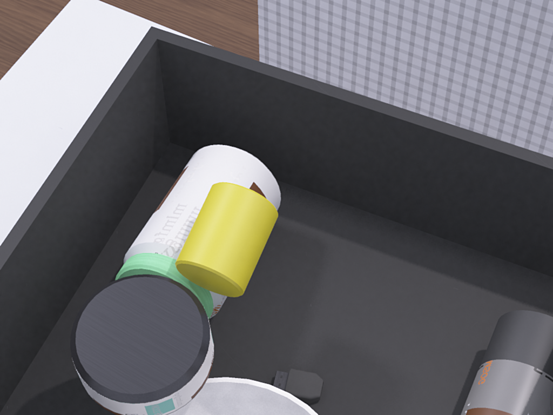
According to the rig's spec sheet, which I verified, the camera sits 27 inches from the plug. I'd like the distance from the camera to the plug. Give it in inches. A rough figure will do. 27 inches
